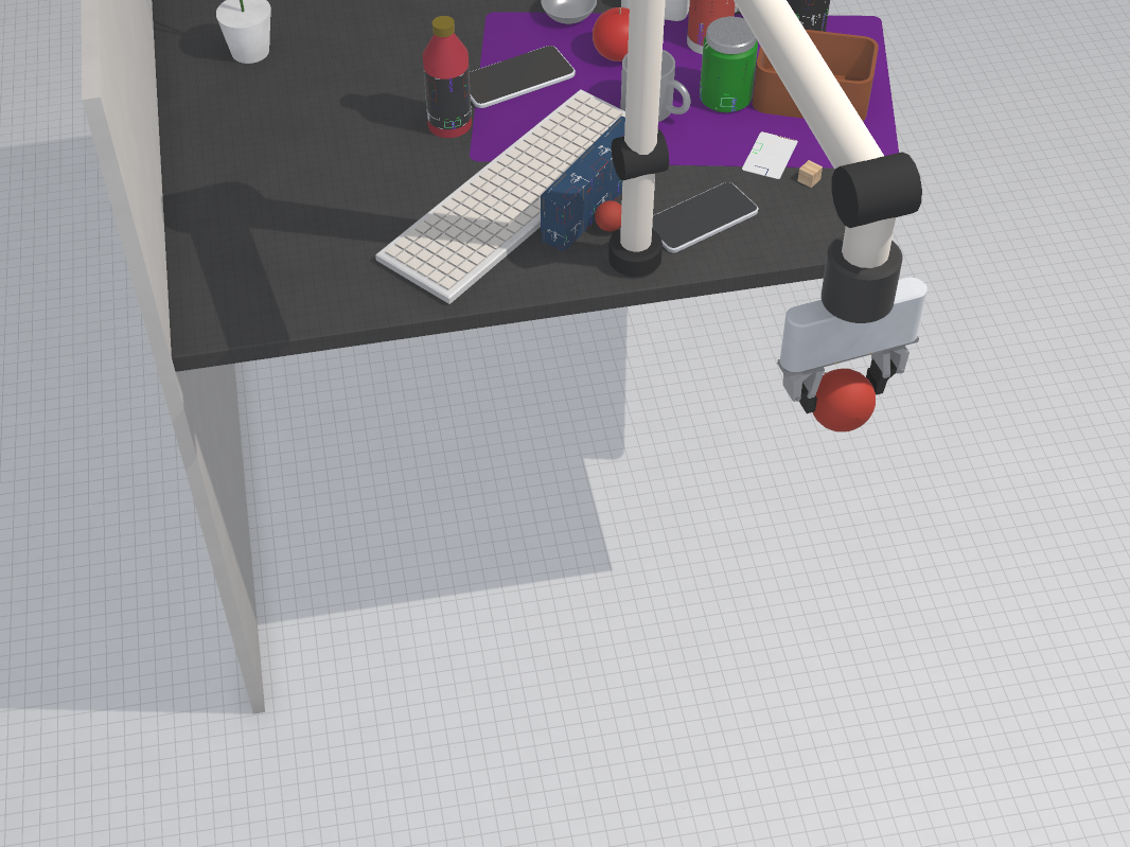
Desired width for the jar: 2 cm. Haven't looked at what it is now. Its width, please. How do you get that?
Distance: about 229.3 cm
Edge pixels: (701, 62), (754, 66)
Size in pixels = sqrt((754 - 701)^2 + (66 - 62)^2) = 53 px
Focal length: about 1650 px
Actual size = distance * size in pixels / focal length = 229.3 * 53 / 1650 = 7.4 cm
